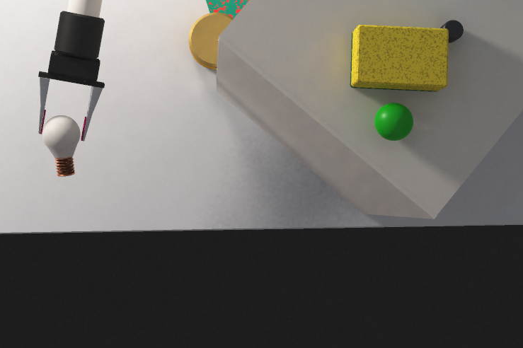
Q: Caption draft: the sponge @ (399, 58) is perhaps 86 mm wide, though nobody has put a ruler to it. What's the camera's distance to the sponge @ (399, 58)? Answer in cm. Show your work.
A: True size ≈ 6.5 cm
Edge pixels: (398, 89), (401, 26)
Apparent size = √((401 − 398)² + (89 − 26)²) = 63 px
Focal length ≈ 890 px
Distance from the camera = focal length × true size ÷ apparent size = 890 × 6.5 ÷ 63 = 91.8 cm
